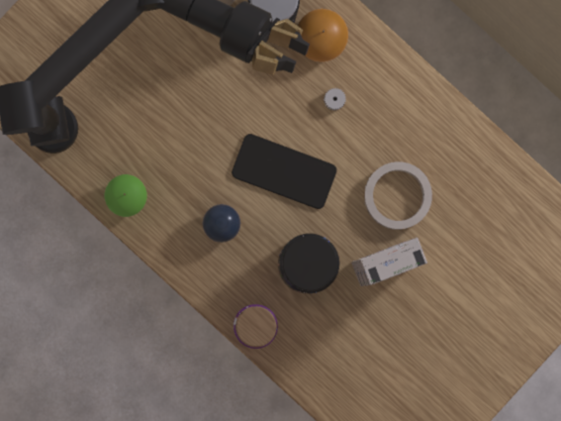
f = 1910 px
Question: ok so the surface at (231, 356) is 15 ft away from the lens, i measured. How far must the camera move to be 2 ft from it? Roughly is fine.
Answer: 13 ft

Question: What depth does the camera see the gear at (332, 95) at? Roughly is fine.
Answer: 12 ft

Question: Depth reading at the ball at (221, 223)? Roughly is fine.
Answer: 12 ft

